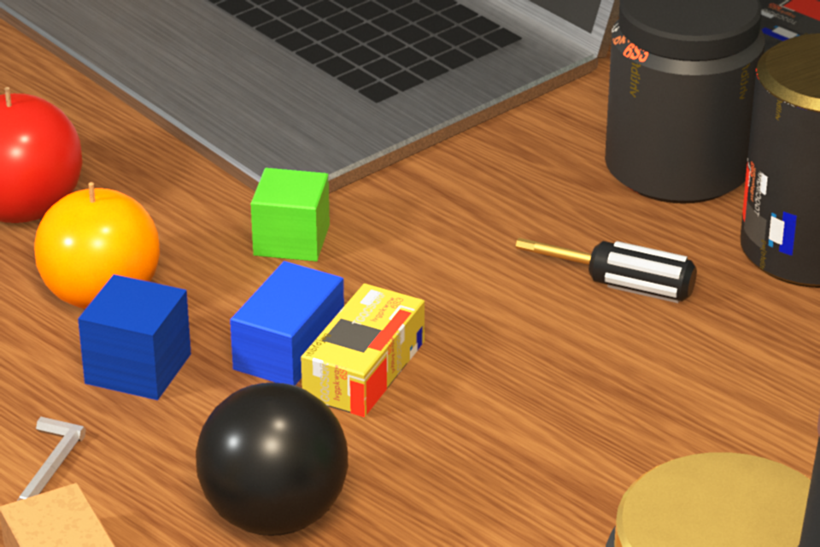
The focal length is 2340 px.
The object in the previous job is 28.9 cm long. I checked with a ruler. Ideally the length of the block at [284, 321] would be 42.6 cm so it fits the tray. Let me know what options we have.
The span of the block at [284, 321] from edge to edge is 3.7 cm.
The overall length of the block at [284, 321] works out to 6.1 cm.
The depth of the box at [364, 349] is 109.8 cm.
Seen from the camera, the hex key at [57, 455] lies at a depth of 106.6 cm.
